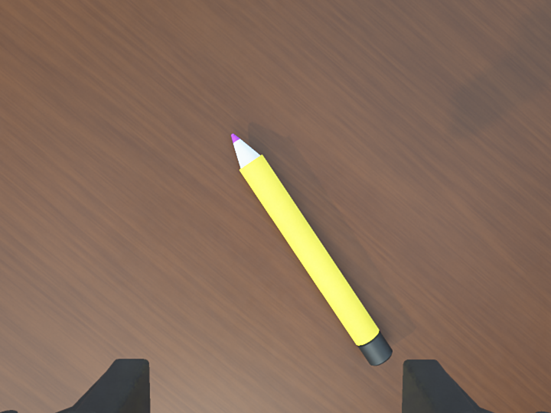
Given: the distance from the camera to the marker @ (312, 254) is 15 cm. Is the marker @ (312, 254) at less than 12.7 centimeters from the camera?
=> nope
